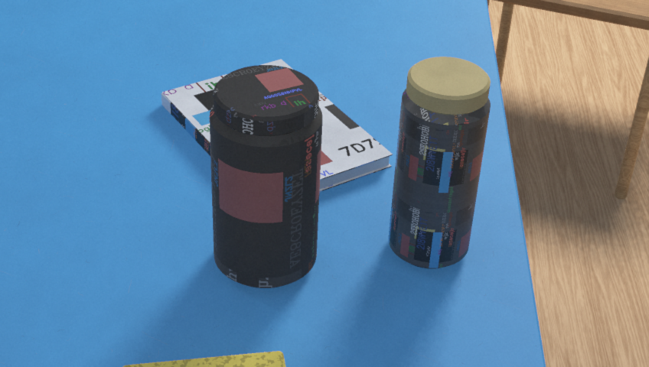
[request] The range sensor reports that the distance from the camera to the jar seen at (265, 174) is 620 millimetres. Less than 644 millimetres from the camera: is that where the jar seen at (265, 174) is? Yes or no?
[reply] yes
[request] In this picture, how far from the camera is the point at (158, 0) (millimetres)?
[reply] 1005 millimetres
